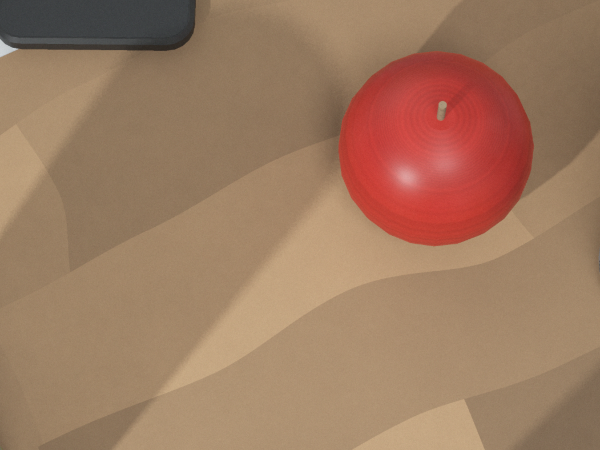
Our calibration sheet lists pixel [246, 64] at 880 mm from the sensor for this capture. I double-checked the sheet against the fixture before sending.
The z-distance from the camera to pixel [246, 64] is 880 mm.
